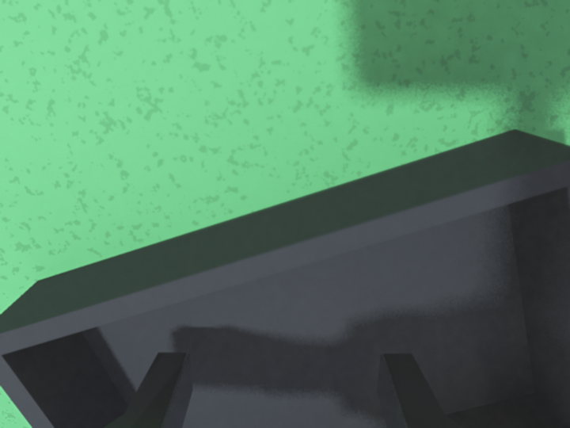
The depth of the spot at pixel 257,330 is 152mm.
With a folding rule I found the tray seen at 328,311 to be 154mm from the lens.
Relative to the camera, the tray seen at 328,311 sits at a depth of 154mm.
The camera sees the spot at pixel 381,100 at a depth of 129mm.
